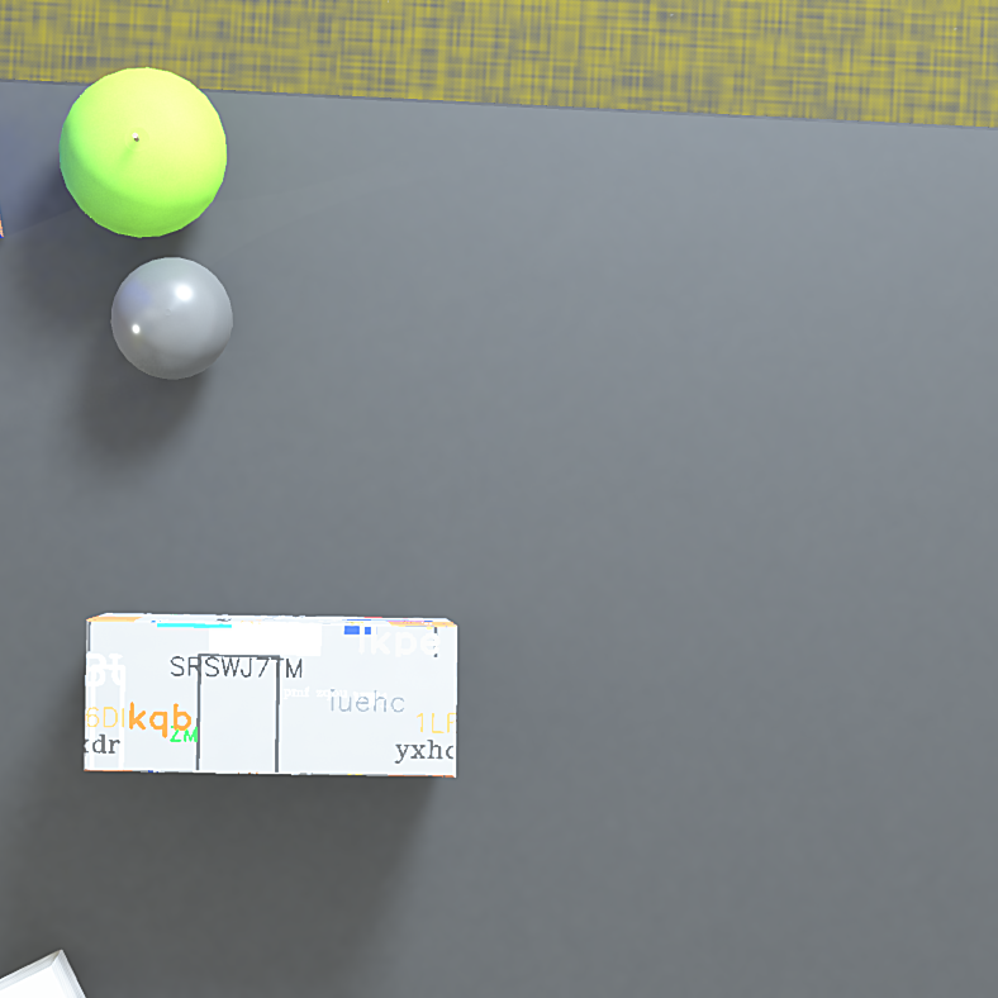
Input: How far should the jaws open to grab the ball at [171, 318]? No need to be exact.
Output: roughly 0.06m
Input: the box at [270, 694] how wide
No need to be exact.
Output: roughly 0.07m
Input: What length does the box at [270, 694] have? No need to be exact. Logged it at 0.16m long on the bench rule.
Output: 0.16m
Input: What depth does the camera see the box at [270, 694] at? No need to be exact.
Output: roughly 0.99m
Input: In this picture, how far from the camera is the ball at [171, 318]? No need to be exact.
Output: roughly 1.04m
